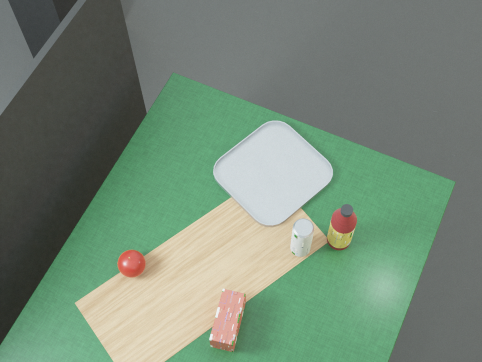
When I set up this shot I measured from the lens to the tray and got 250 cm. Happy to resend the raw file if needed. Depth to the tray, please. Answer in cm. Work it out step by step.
Depth ≈ 250.0 cm, as given
No estimate is needed, so the answer is 250.0 cm.
